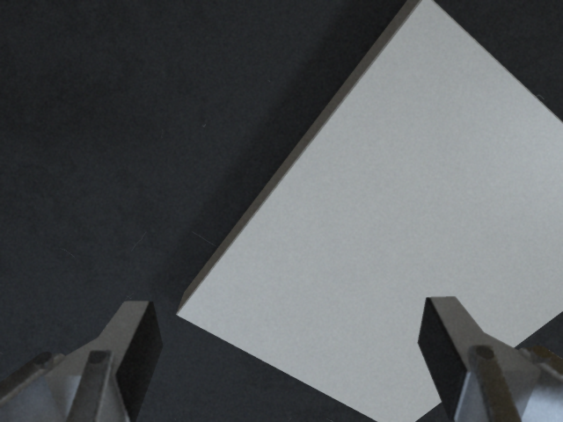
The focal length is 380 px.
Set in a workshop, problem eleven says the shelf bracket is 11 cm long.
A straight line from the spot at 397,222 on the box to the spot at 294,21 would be 12.7 cm long.
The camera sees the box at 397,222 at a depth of 22.8 cm.
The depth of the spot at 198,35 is 20.9 cm.
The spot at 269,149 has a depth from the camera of 23.7 cm.
